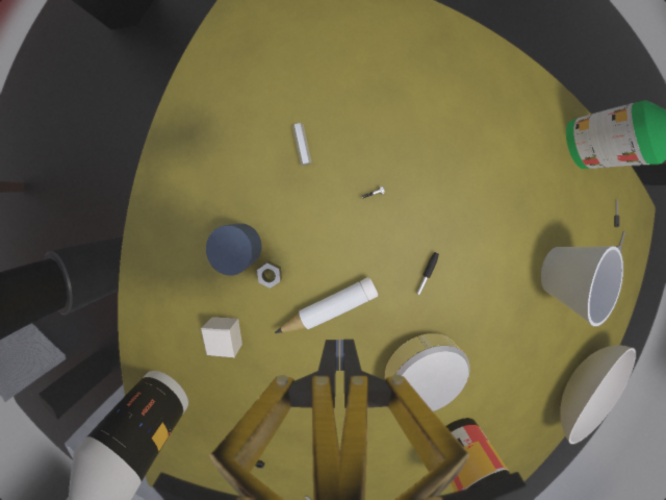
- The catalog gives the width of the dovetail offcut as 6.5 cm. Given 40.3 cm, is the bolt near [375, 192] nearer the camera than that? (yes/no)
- yes
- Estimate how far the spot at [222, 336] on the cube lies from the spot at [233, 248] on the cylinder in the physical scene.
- approx 8.2 cm
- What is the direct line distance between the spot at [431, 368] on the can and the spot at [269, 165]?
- Roughly 23.3 cm in a straight line.
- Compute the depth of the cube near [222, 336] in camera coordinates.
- Looks like 20.4 cm.
